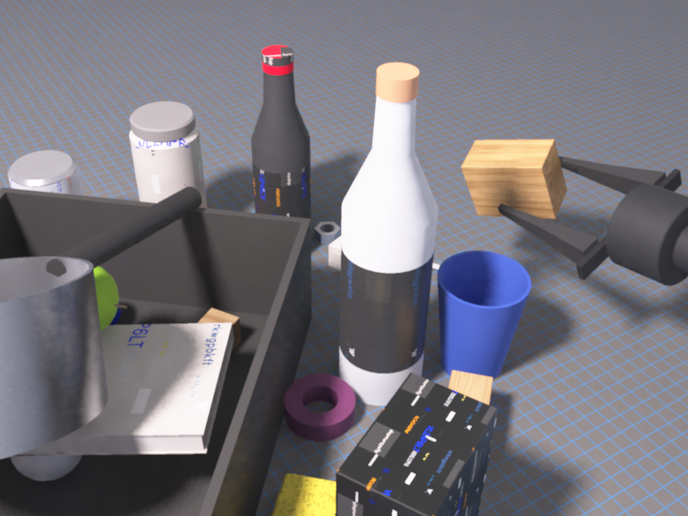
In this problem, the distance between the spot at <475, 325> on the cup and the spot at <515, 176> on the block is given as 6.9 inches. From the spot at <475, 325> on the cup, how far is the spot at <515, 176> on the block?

6.9 inches

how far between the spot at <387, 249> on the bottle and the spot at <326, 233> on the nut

13 inches

